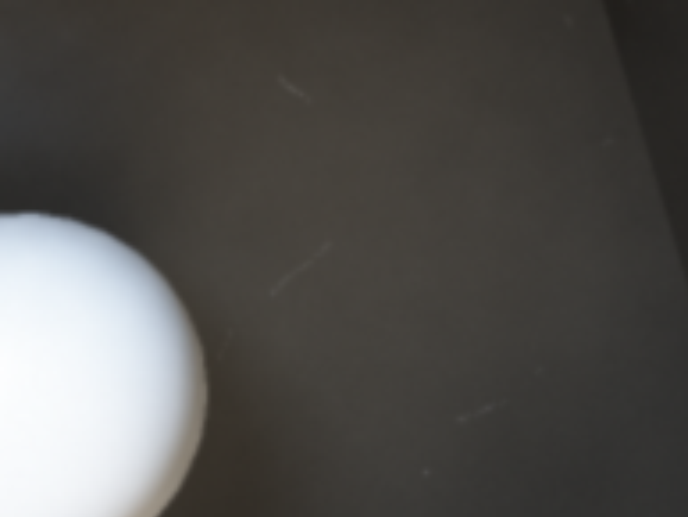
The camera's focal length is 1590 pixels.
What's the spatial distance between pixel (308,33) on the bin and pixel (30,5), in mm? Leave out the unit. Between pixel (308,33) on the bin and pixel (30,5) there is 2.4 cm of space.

24

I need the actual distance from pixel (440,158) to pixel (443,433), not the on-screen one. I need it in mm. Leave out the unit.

36

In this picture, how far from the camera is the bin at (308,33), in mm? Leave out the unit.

143

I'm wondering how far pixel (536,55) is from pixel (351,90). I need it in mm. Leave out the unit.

18

